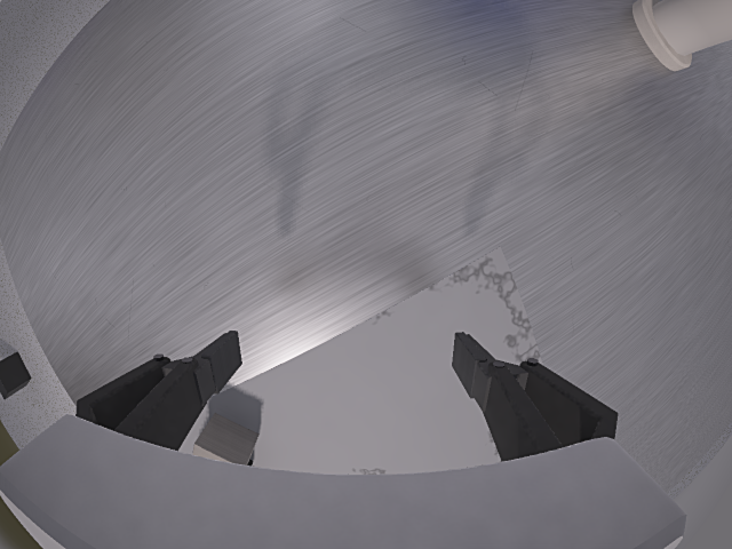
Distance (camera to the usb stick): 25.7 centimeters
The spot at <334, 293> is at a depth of 20 centimeters.
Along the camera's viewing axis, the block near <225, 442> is 19.7 centimeters out.
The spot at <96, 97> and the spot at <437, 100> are 29.2 centimeters apart.
